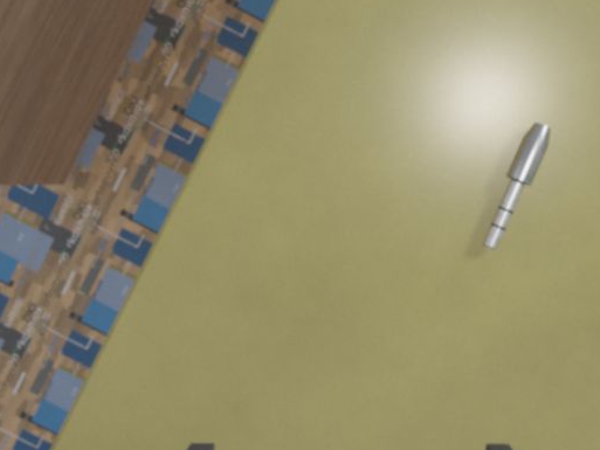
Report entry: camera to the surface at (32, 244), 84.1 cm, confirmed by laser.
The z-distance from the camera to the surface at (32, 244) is 84.1 cm.
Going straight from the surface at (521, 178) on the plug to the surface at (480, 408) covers 8 cm.
